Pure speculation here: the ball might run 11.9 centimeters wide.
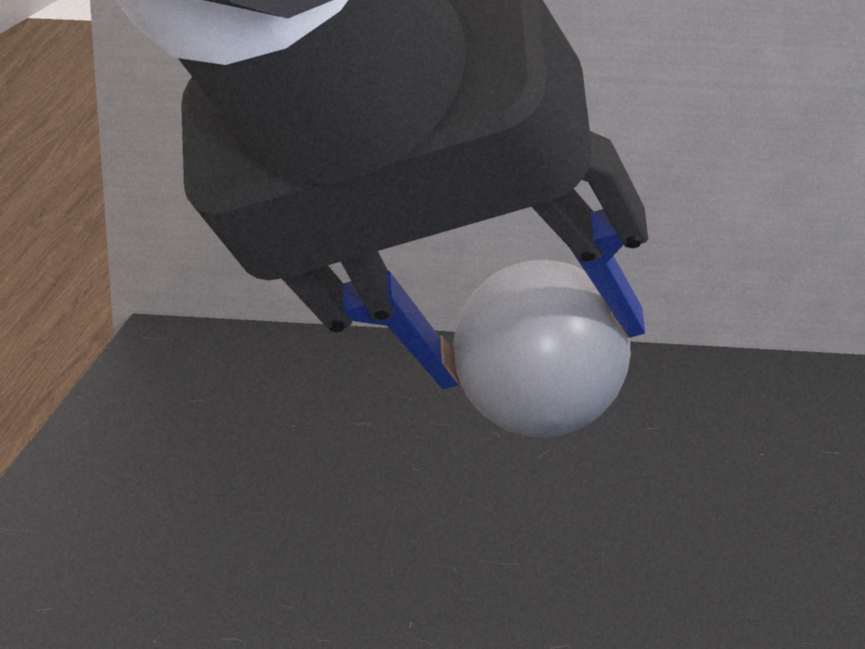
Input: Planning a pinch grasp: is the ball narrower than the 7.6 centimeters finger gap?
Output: Yes
